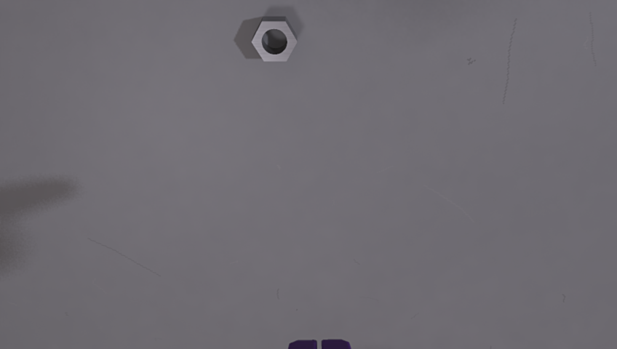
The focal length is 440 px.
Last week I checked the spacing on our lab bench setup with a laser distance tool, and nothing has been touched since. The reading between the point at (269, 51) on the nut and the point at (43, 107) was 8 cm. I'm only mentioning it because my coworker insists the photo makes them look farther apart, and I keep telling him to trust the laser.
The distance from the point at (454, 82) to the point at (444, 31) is 2 cm.
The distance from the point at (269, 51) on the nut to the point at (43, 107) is 8 cm.
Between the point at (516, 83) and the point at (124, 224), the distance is 16 cm.
